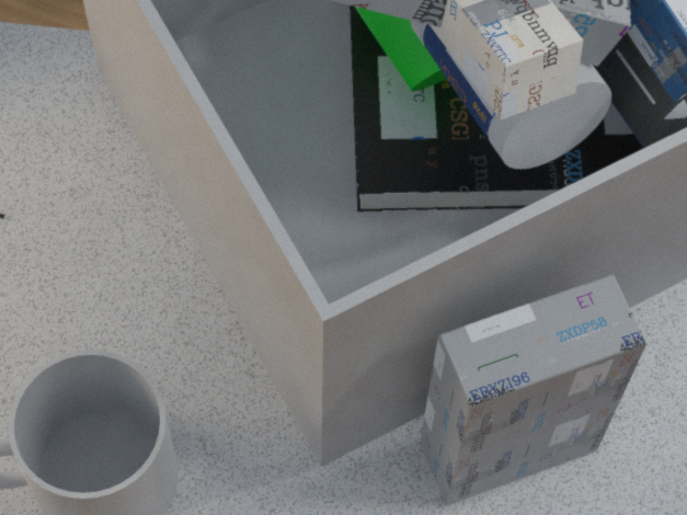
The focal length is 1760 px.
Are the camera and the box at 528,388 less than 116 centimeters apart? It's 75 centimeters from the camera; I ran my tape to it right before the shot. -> Yes
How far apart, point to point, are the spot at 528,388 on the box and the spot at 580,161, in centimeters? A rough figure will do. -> Roughly 21 centimeters
